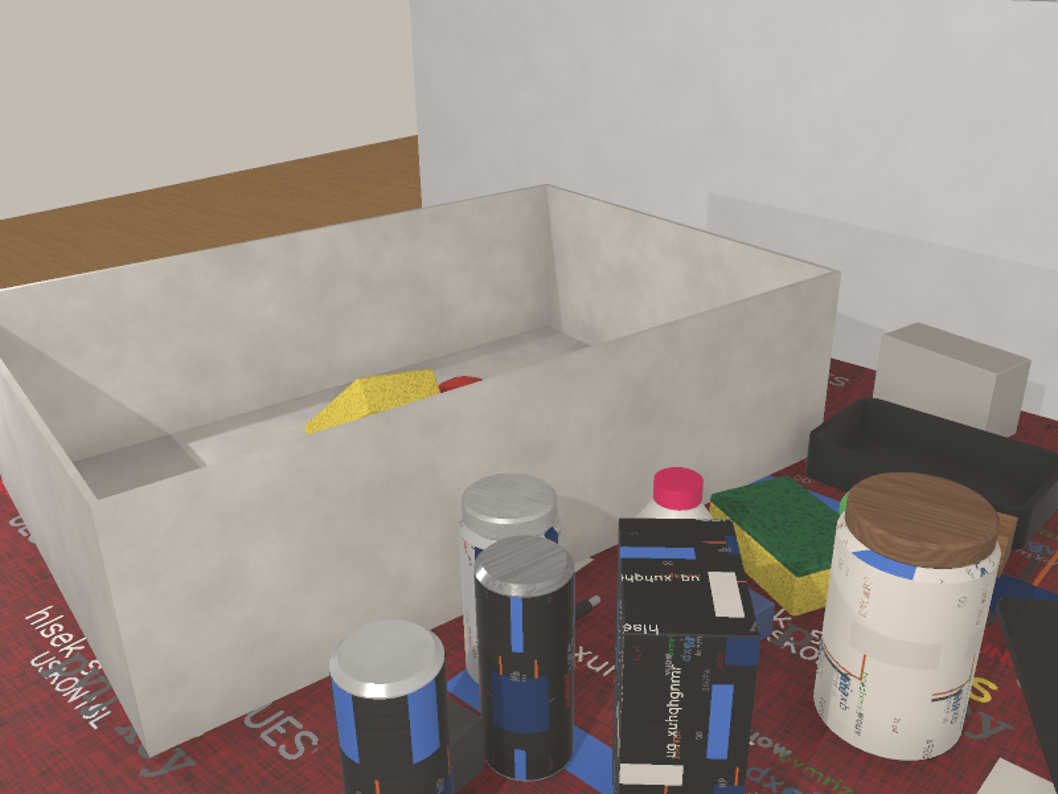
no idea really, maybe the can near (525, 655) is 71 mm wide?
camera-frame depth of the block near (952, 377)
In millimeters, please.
903 mm
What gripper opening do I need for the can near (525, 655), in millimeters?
51 mm
